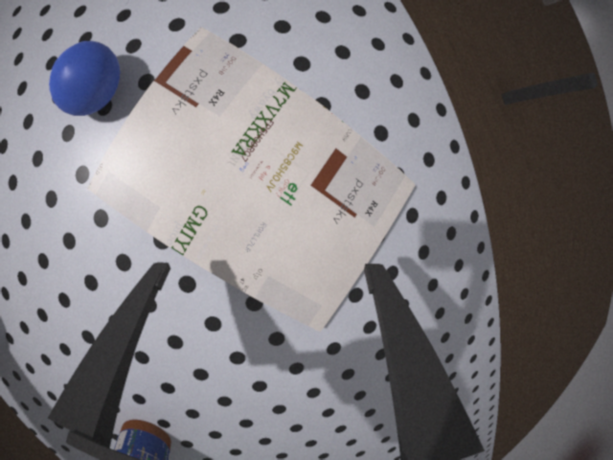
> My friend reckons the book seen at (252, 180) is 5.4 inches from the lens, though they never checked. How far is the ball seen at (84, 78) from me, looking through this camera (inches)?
Its depth is about 4.5 inches.
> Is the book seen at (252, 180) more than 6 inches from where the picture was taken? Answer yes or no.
yes
